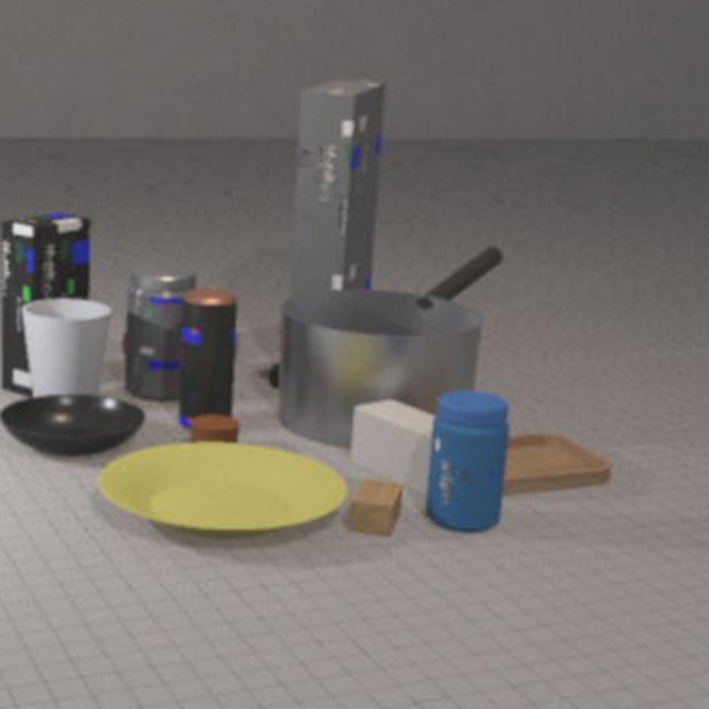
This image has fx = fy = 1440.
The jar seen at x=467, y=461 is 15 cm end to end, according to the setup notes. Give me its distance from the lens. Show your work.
True span = 15.0 cm (from the question)
Endpoints: (461, 532), (473, 392)
Span in the image = √((473 − 461)² + (532 − 392)²) = 141 px
Distance = focal length × true span / span in the image = 1440 × 15.0 / 141 = 153.2 cm
